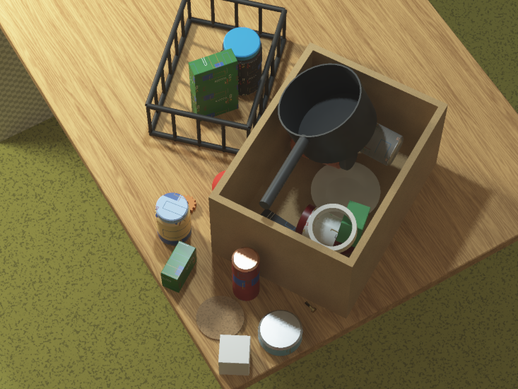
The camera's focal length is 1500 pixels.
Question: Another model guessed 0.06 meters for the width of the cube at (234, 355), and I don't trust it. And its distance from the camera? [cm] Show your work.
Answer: Actual size ≈ 5.7 cm
Endpoints: (219, 354), (249, 355)
Size in pixels = sqrt((249 - 219)^2 + (355 - 354)^2) = 30 px
Depth = focal length * actual size / size in pixels = 1500 * 5.7 / 30 = 285.0 cm
